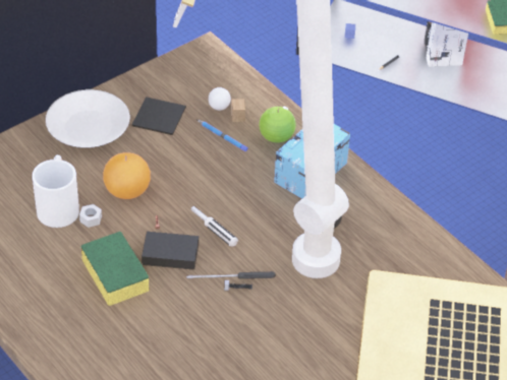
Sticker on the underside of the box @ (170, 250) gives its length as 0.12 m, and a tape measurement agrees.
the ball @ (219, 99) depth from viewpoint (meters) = 3.32
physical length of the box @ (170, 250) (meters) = 0.12
